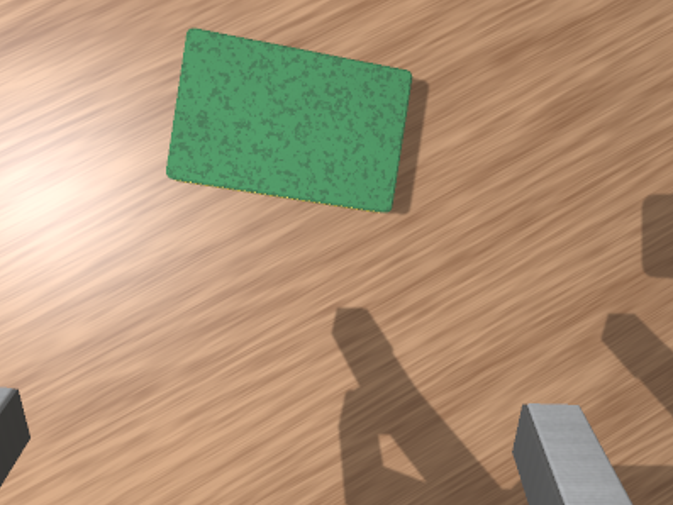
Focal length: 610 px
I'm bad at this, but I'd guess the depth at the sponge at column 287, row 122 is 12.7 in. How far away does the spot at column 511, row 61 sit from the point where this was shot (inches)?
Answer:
11.7
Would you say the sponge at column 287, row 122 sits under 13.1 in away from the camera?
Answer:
yes
